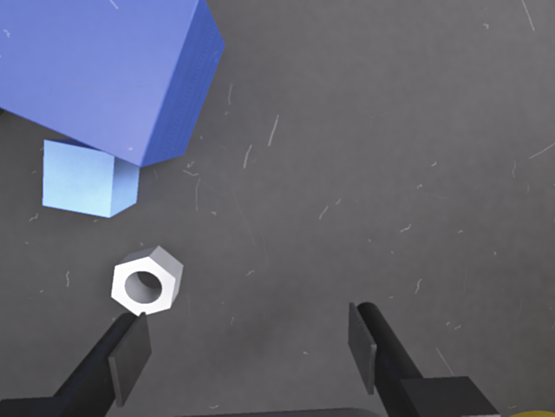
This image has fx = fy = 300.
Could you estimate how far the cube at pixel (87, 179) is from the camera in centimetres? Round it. 13cm
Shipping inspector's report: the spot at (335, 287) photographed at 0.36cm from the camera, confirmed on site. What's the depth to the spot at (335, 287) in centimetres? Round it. About 19cm, going by the photo. Is 0.36cm a typo?
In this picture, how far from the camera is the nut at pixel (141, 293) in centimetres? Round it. 17cm
